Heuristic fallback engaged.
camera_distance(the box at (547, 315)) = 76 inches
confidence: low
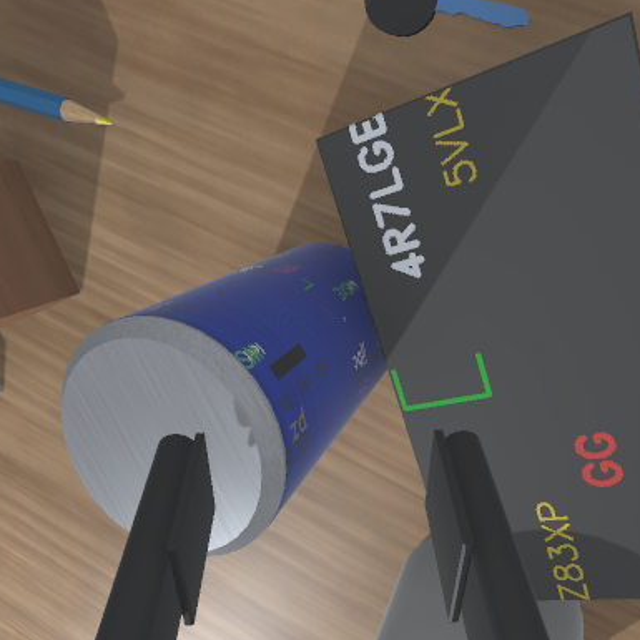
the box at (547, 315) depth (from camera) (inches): 6.6
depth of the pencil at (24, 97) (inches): 10.5
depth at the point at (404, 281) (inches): 7.1
